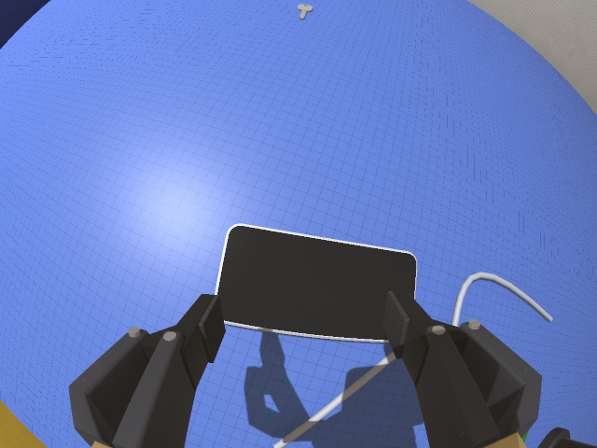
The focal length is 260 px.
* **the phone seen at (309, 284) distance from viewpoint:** 17 centimeters
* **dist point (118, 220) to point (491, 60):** 57 centimeters
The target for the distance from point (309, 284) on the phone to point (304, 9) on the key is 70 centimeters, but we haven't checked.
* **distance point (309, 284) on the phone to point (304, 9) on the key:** 34 centimeters
